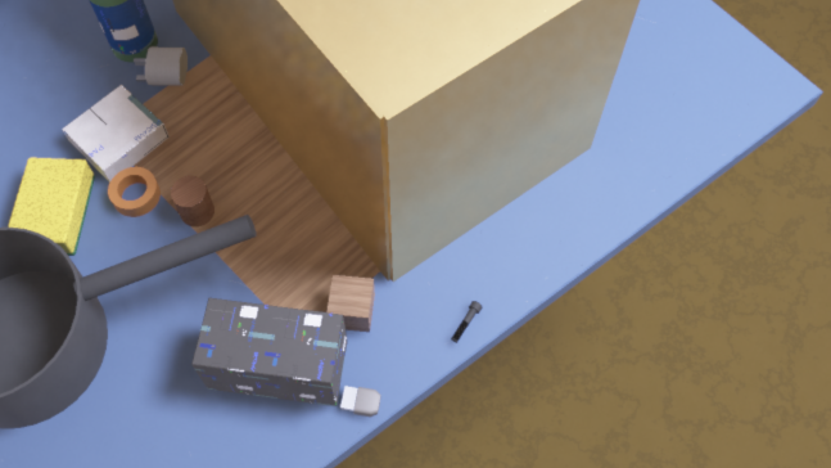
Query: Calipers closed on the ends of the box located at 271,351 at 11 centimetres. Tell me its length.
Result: 11 centimetres
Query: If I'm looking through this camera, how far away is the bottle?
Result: 82 centimetres
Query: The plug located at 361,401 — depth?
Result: 71 centimetres
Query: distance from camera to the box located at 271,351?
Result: 68 centimetres
